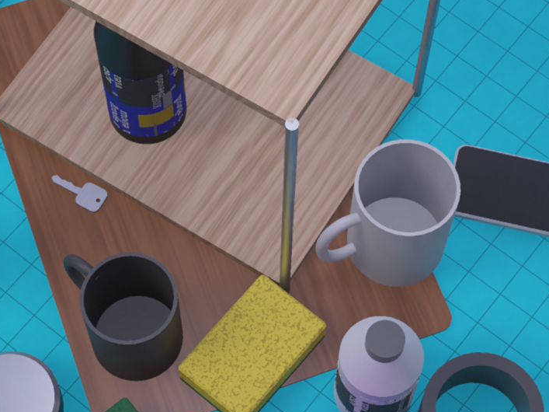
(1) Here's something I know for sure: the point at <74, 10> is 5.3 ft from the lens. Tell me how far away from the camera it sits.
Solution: 5.3 ft
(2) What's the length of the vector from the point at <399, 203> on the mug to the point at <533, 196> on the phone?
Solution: 0.4 ft
